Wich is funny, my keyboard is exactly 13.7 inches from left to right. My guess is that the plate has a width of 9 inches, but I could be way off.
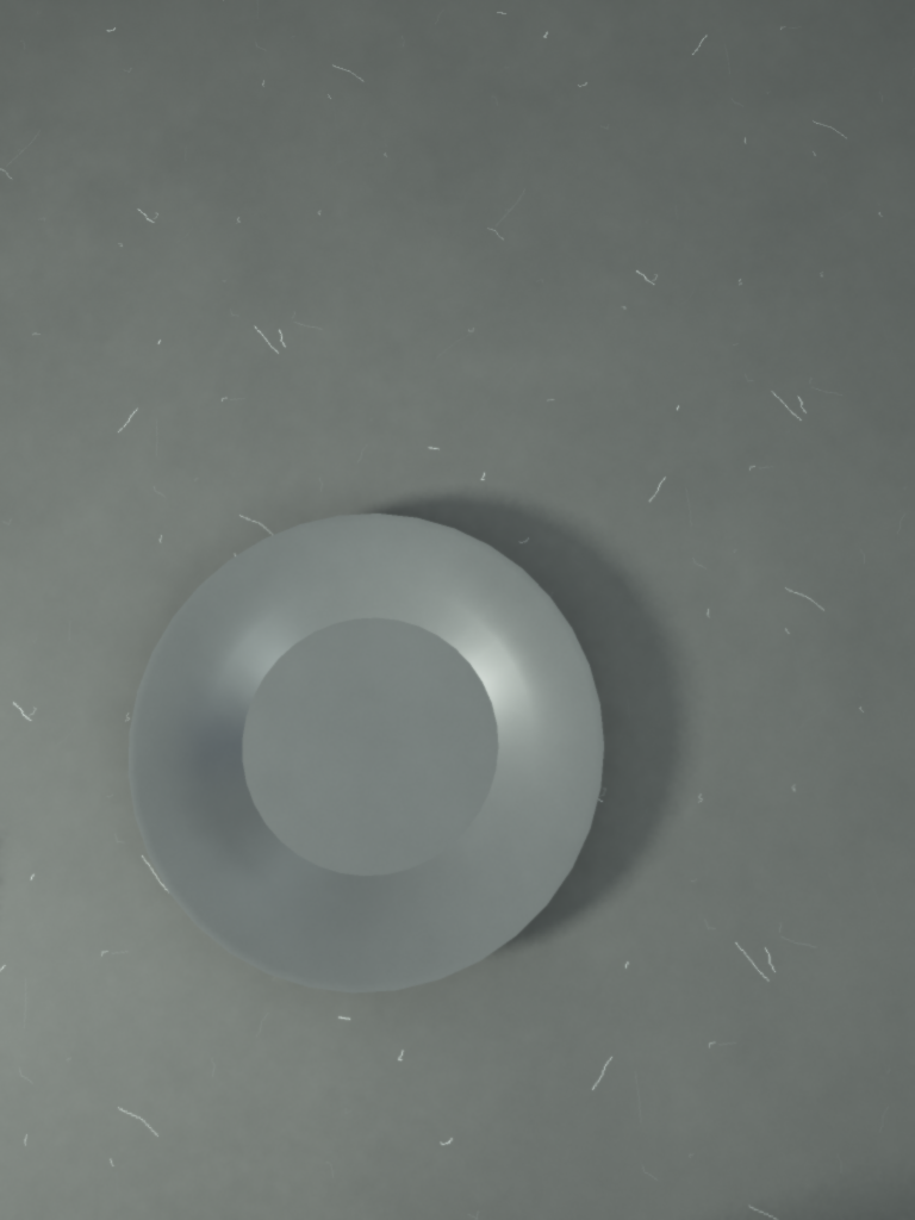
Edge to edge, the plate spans 6.6 inches.
